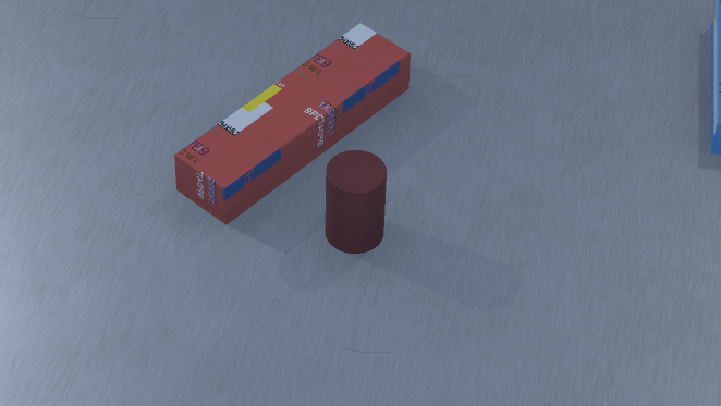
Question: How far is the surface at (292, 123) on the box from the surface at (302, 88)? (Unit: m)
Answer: Somewhere around 0.04 meters.

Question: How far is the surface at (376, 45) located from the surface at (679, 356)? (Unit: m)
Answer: Roughly 0.32 meters.

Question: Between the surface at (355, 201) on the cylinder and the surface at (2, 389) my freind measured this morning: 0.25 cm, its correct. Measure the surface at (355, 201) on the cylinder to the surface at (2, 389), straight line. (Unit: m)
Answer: It looks closer to 0.25 meters, so I'd double-check that 0.25 cm.

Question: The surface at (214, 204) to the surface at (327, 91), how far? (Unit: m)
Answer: Around 0.12 meters, point to point.

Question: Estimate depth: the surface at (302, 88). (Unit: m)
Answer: It's about 1.4 meters away.

